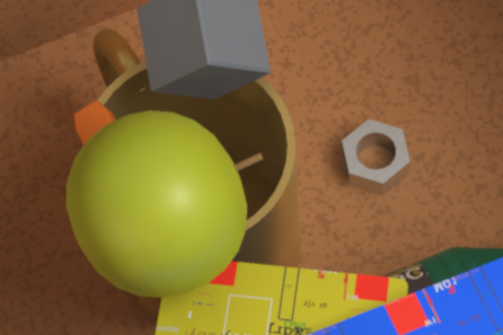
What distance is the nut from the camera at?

95.1 centimetres

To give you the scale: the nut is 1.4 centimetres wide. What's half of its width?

0.7 centimetres

